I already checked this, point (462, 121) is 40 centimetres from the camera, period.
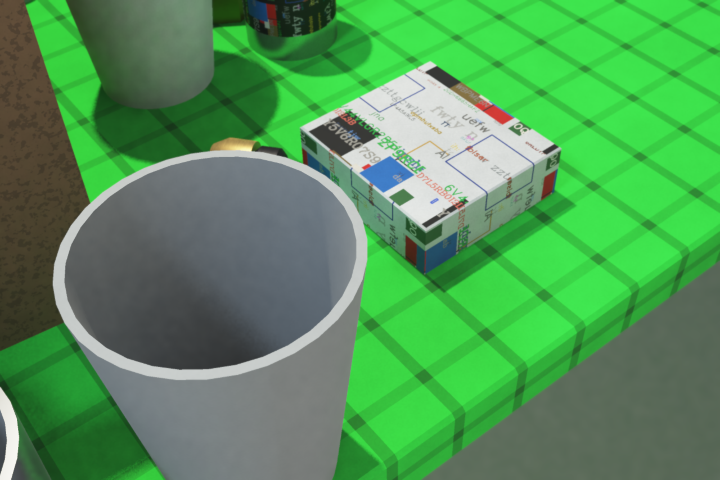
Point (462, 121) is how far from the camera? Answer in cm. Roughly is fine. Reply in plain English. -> 40 centimetres from the camera.
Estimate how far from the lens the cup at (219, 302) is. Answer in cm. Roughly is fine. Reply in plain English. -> That's 31 centimetres.
